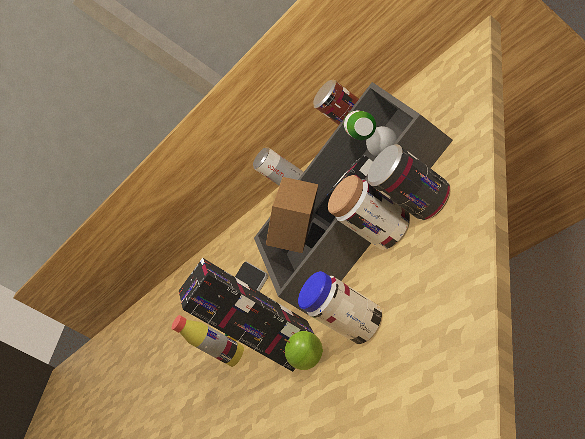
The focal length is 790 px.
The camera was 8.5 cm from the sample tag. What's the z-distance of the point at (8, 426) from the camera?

Roughly 244 cm

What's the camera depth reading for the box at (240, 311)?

Roughly 124 cm

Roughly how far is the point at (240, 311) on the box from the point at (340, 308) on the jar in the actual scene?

Roughly 19 cm

